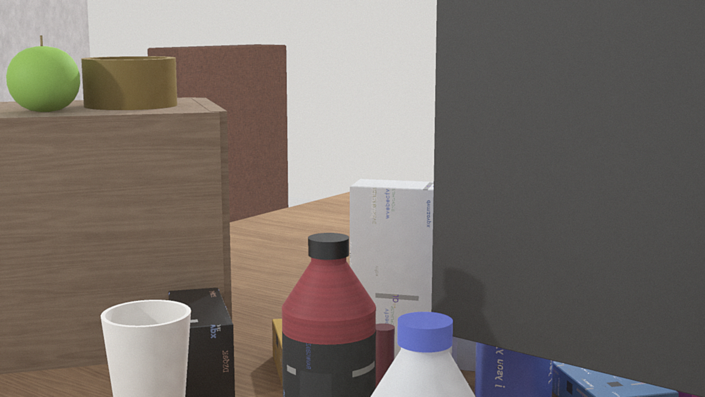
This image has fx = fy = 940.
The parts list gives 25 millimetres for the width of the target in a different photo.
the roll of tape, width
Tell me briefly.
51 millimetres

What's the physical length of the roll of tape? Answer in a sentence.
That's around 90 millimetres.

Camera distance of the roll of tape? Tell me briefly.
901 millimetres, roughly.

